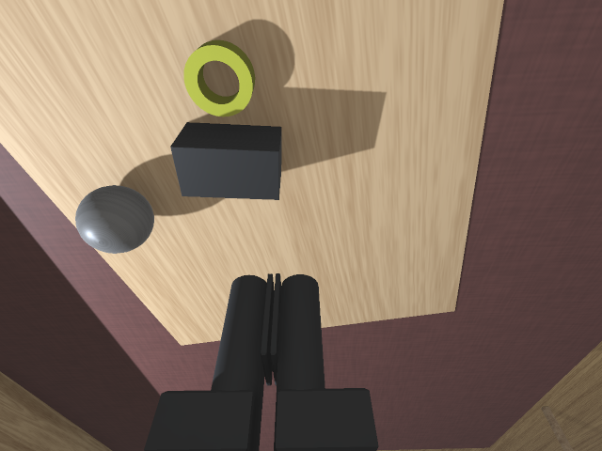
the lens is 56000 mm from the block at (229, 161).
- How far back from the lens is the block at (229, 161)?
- It looks closer to 255 mm, so I'd double-check that 56000 mm.
